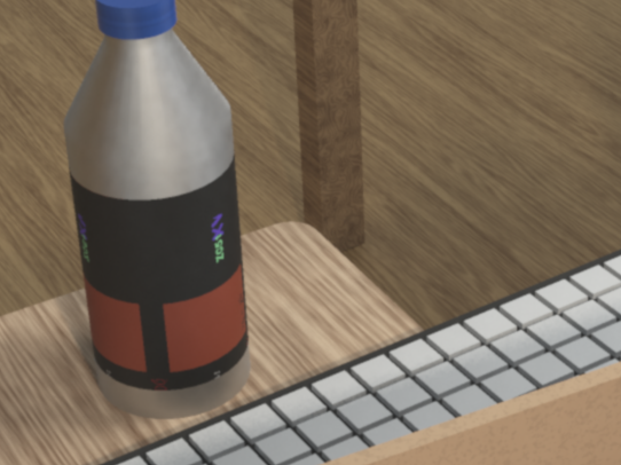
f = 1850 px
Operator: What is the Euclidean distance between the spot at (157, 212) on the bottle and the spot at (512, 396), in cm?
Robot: 16
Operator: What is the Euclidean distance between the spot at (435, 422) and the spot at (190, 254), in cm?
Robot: 11.7
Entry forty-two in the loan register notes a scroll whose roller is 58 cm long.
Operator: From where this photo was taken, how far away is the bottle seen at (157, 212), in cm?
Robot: 70.8
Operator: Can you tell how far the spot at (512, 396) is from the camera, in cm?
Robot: 73.8
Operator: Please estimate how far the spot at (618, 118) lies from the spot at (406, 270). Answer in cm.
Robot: 46.8
